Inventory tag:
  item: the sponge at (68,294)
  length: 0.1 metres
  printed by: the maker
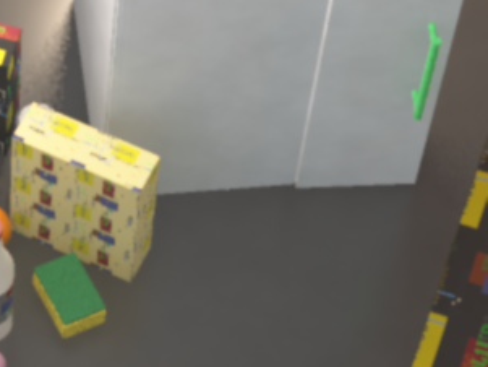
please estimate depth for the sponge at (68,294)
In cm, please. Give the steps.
Actual size ≈ 10.0 cm (your figure)
Endpoints: (50, 261), (87, 326)
Size in the image = √((87 - 50)² + (326 - 261)²) = 75 px
Focal length ≈ 2720 px
Distance from the camera = focal length · actual size / size in the image = 2720 · 10.0 / 75 = 362.7 cm
